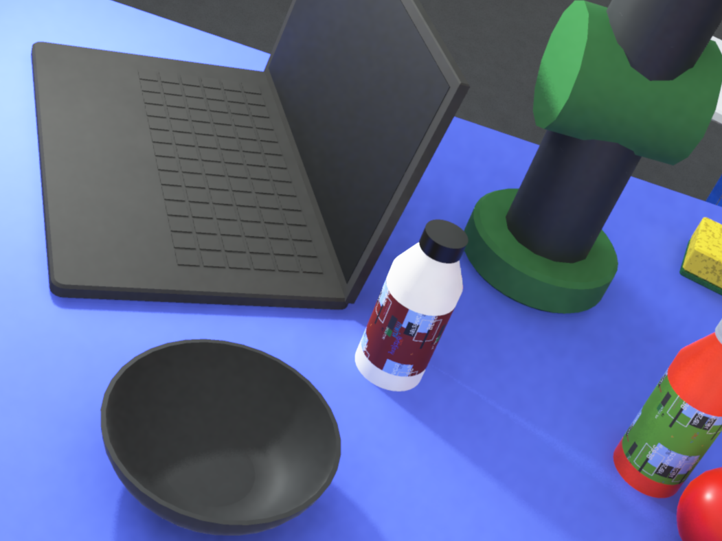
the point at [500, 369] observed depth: 0.83 metres
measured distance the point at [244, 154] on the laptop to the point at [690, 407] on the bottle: 0.42 metres
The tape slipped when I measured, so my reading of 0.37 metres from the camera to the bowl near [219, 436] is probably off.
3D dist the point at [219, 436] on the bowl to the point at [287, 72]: 0.41 metres
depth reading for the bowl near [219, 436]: 0.69 metres
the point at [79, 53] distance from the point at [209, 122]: 0.13 metres
